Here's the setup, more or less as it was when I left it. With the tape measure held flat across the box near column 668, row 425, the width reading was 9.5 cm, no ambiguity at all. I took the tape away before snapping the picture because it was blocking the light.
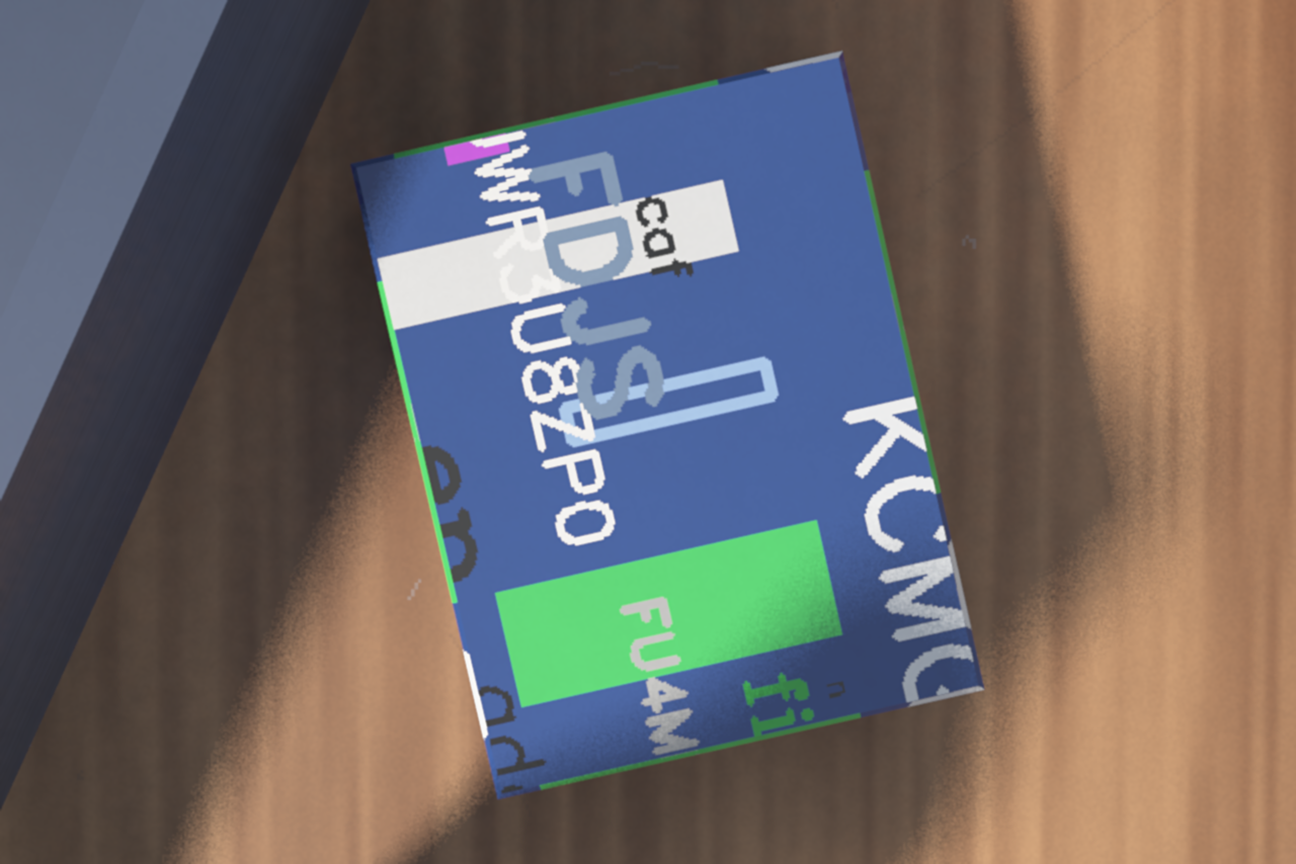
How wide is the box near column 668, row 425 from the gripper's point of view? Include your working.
Actual span = 9.5 cm, as given
No estimate is needed, so the answer is 9.5 cm.
